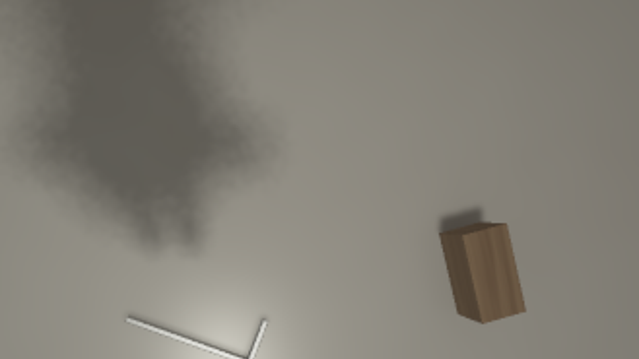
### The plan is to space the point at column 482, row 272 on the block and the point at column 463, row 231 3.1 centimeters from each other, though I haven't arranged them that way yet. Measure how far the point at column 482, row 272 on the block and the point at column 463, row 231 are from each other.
2.2 centimeters

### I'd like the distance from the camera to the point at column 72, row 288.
19.9 centimeters

